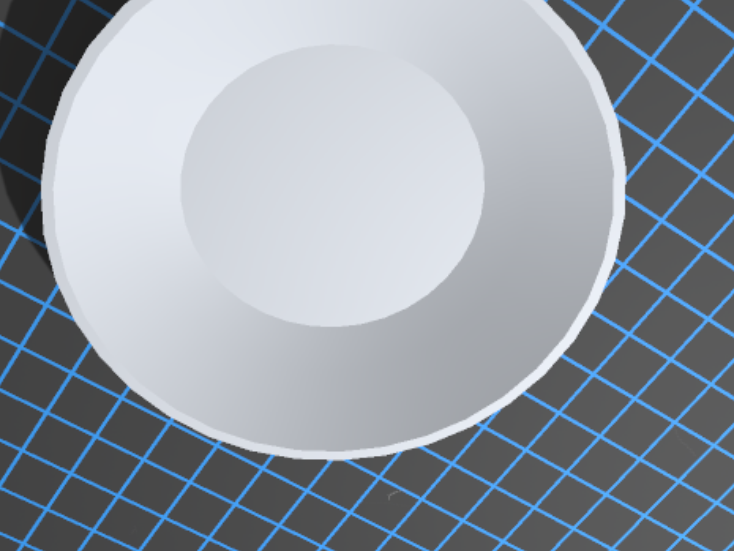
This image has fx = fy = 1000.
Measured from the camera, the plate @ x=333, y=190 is 26.8 cm away.
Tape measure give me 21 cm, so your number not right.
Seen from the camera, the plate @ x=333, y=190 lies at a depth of 21 cm.
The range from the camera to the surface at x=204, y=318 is 21.7 cm.
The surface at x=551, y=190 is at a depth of 20.5 cm.
